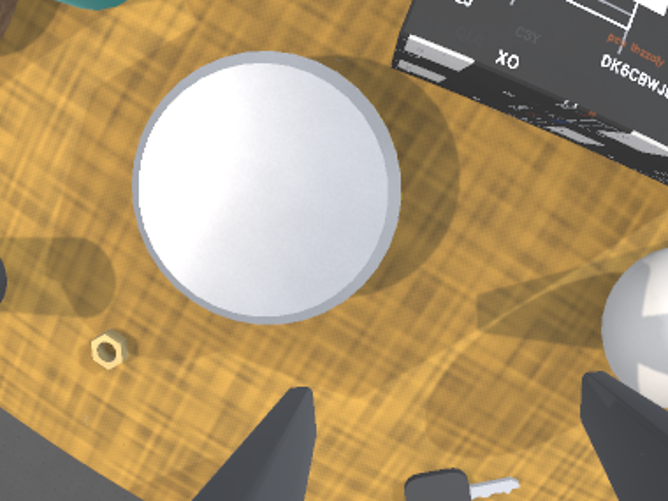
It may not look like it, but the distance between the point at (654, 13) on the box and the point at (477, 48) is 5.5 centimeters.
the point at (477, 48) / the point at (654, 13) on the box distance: 5.5 centimeters
